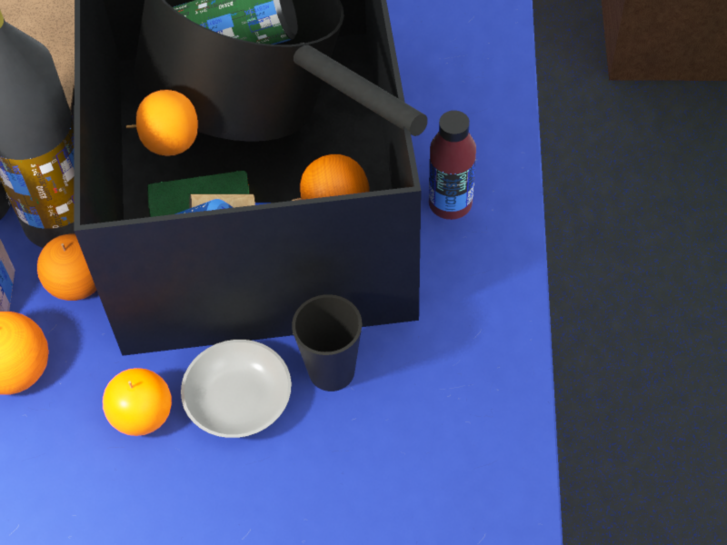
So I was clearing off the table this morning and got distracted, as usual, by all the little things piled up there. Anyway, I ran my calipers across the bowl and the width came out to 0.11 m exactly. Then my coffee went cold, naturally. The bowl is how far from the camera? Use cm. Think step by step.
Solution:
Physical span ≈ 11.0 cm (from the question)
Endpoints: (181, 388), (290, 388)
Apparent span = 290 − 181 = 109 px
Focal length ≈ 1270 px
Depth = focal length × physical span ÷ apparent span = 1270 × 11.0 ÷ 109 = 128.2 cm
